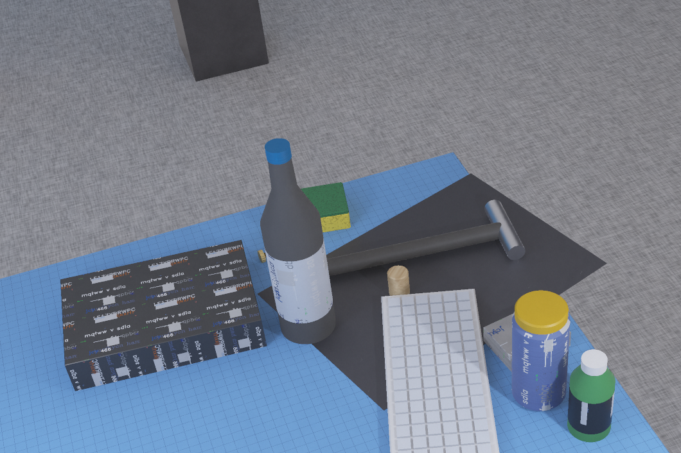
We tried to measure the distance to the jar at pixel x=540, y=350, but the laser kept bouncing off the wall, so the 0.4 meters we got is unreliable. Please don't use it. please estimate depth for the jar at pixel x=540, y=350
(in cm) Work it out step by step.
Actual span ~ 6.6 cm
Opposite edges: (512, 350), (568, 350)
Span in pixels = 568 - 512 = 56 px
Focal length ~ 1090 px
Depth = focal length * actual span / span in pixels = 1090 * 6.6 / 56 = 128.5 cm
